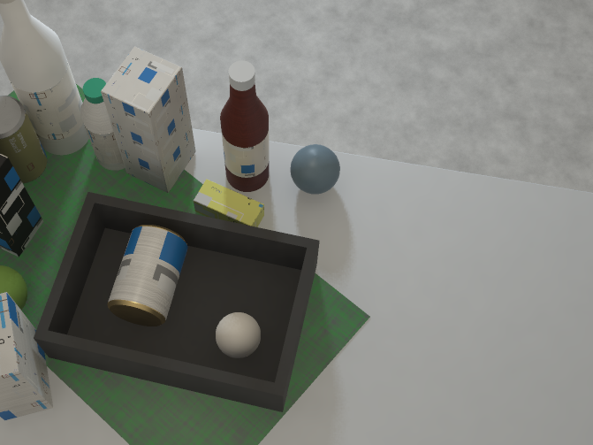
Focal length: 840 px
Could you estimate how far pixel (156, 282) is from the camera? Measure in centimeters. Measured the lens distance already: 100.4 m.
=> I think there's been a mix-up: it looks like 100.4 centimetres, not 100.4 m.
